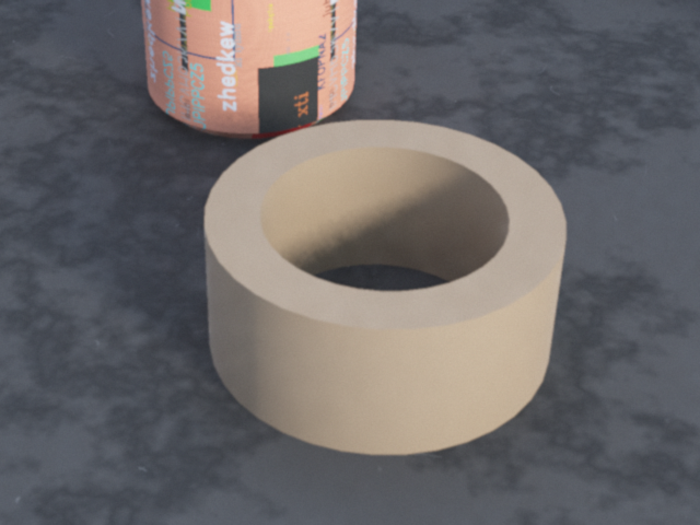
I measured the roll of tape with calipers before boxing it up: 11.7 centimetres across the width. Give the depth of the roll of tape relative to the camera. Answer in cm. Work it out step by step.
Actual span ≈ 11.7 cm, as given
Endpoints: (207, 287), (558, 287)
Apparent span = 558 - 207 = 351 px
Focal length ≈ 1430 px
Distance = focal length · actual span / apparent span = 1430 · 11.7 / 351 = 47.7 cm
